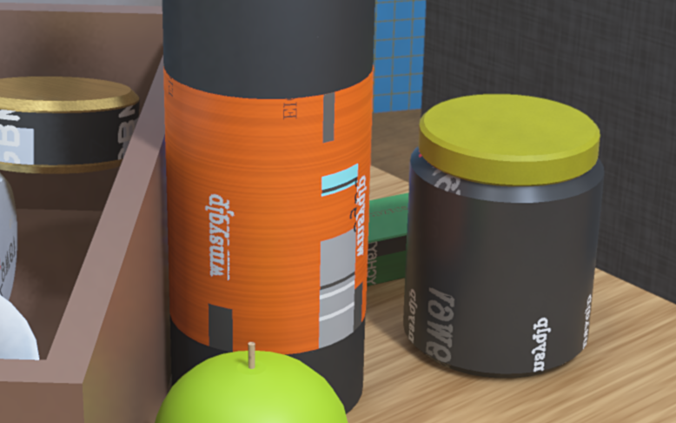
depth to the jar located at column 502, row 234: 0.686 metres
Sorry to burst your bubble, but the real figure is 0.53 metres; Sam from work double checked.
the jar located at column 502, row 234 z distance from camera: 0.53 metres
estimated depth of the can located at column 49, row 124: 0.561 metres
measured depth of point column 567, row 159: 0.527 metres
